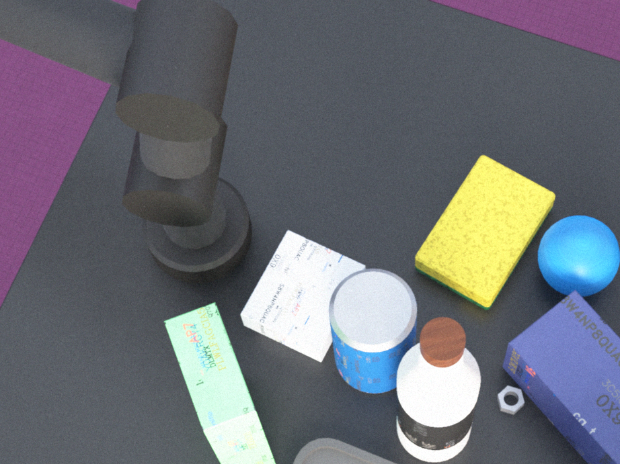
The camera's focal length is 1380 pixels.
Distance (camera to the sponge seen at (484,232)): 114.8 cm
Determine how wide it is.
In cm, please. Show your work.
Depth = 114.8 cm (your figure)
Edges: (446, 208), (522, 255)
Apparent size = √((522 − 446)² + (255 − 208)²) = 89 px
Physical size = depth × apparent size / focal length = 114.8 × 89 / 1380 = 7.4 cm
